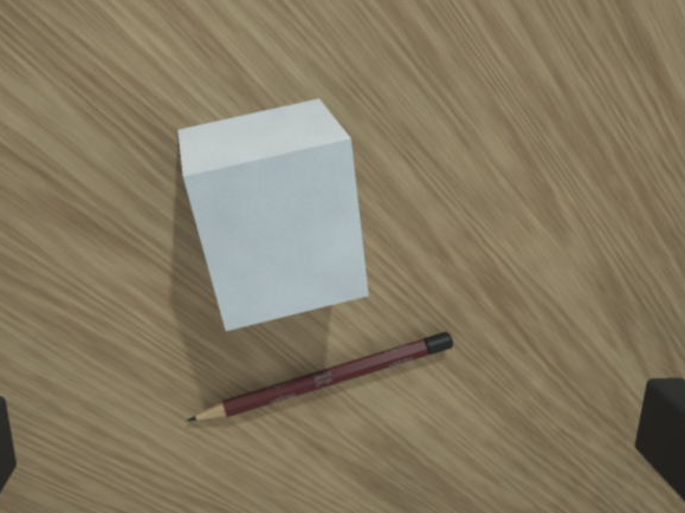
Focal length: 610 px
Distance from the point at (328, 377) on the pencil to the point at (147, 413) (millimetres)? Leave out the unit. 77
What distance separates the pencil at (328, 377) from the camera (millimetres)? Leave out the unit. 260
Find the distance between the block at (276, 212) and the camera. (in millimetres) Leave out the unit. 177
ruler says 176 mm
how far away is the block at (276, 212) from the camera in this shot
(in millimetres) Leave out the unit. 176
